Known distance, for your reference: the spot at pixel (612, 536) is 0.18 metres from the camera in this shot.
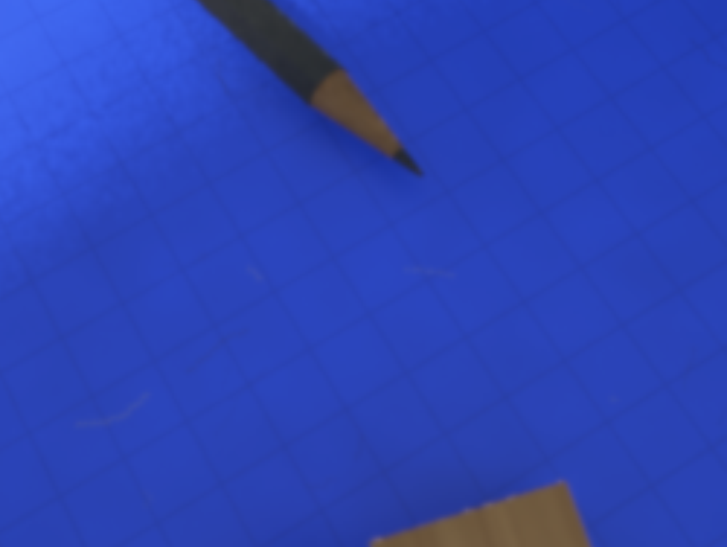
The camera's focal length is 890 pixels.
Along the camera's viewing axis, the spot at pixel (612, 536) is 0.18 metres out.
